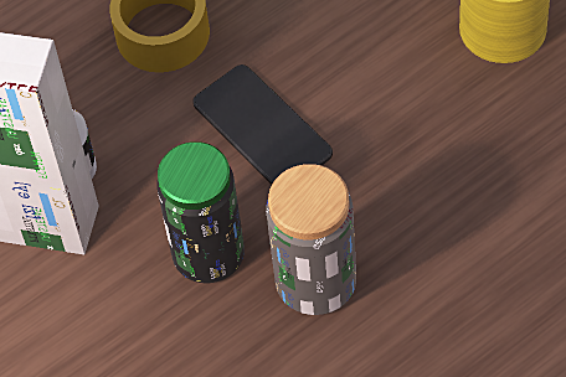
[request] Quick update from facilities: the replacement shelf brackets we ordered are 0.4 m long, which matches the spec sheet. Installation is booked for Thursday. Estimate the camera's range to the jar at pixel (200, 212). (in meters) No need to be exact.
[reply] Roughly 1.6 m.
